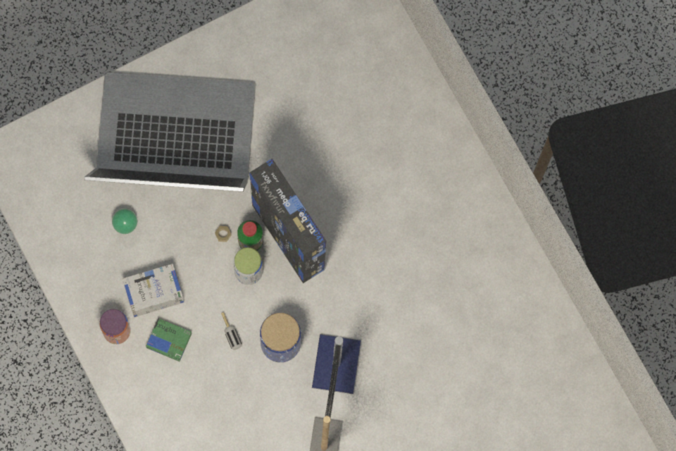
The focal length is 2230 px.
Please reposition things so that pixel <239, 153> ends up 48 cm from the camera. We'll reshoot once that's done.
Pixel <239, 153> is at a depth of 498 cm.
